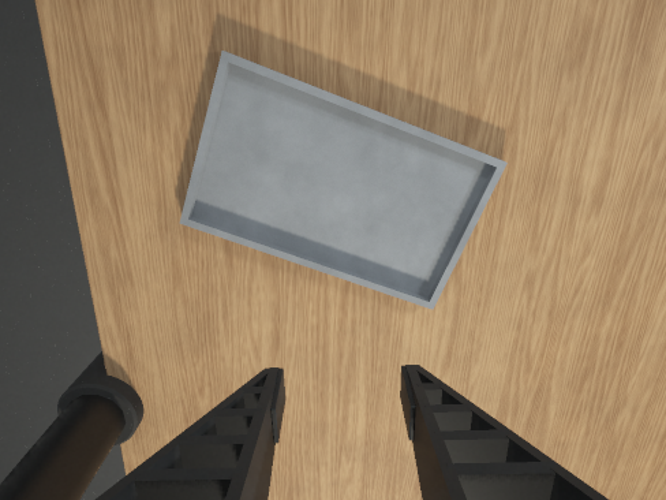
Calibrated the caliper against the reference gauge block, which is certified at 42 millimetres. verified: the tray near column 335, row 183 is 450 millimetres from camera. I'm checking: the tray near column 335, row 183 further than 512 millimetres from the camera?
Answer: no
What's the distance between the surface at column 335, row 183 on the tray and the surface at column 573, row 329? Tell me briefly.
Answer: Straight line: 334 millimetres.
